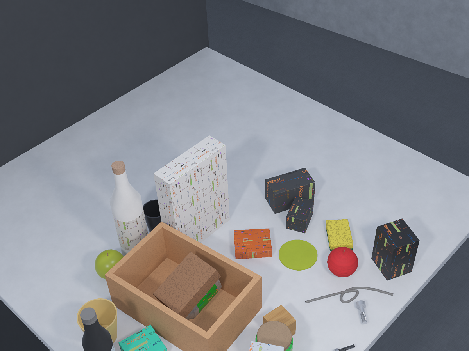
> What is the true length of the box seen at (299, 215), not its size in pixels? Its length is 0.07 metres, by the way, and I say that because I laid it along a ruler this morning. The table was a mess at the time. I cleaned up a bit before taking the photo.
0.07 metres
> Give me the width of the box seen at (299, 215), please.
0.05 metres
